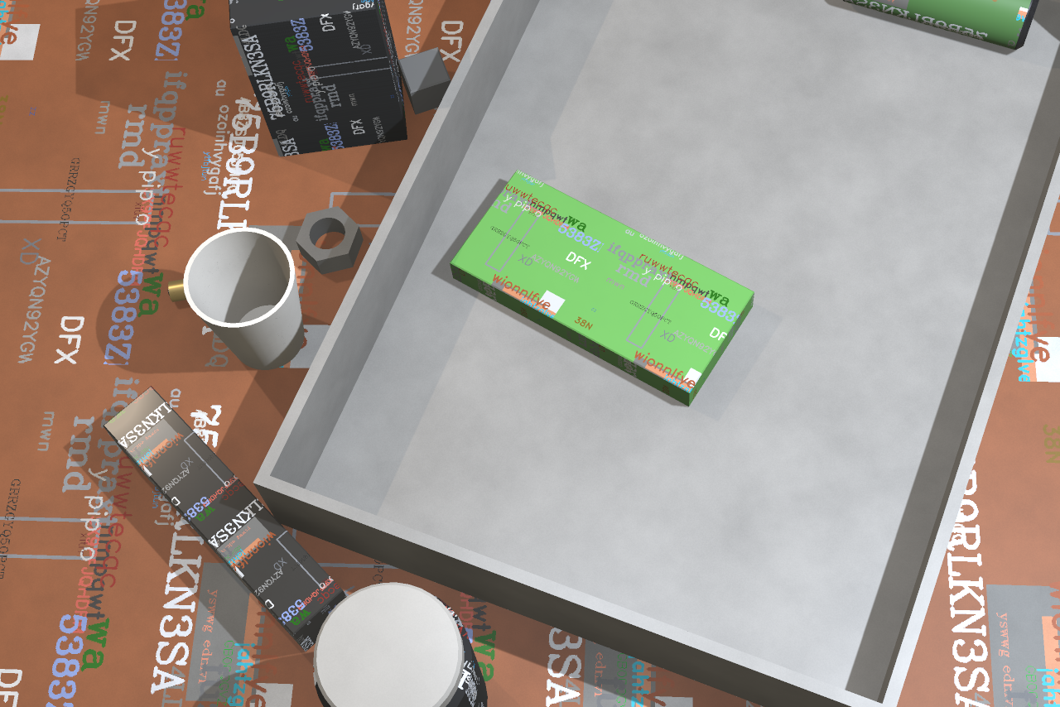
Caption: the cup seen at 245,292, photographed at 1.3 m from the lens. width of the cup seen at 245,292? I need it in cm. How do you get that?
Distance from the camera ≈ 130.0 cm, as given
Opposite edges: (205, 241), (301, 344)
Span in pixels = √((301 − 205)² + (344 − 241)²) = 141 px
Focal length ≈ 1680 px
Actual span = distance from the camera × span in pixels / focal length = 130.0 × 141 / 1680 = 10.9 cm
